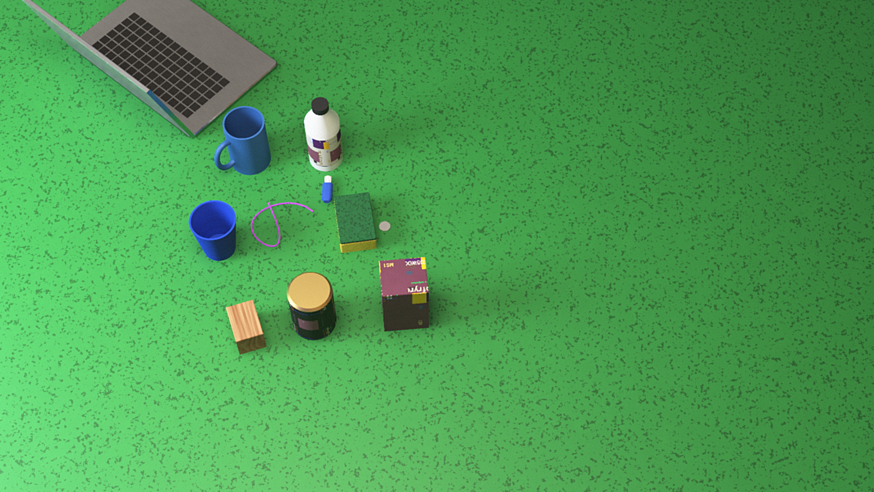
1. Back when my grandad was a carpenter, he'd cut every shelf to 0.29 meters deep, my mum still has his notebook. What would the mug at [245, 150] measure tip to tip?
0.12 meters
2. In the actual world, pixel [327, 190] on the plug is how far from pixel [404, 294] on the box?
0.33 meters
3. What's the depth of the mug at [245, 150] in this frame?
2.22 meters
